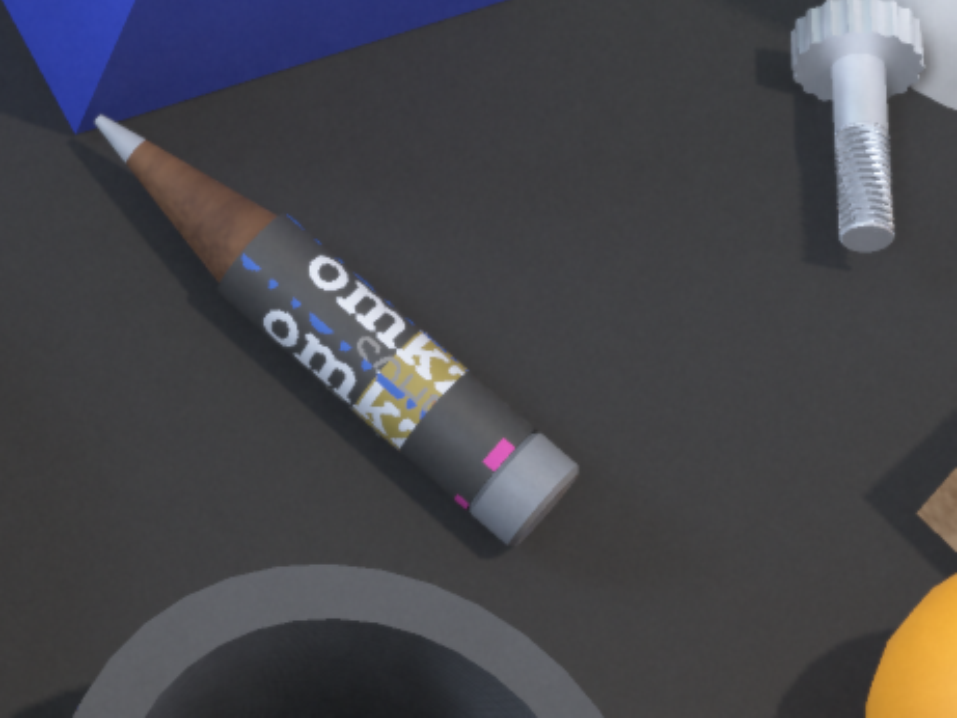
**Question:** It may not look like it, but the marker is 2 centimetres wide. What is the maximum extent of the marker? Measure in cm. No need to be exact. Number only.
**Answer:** 12

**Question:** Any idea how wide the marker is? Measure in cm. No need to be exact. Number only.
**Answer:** 2

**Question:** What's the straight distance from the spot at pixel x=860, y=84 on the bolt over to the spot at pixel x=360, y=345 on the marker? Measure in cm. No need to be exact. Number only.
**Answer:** 13

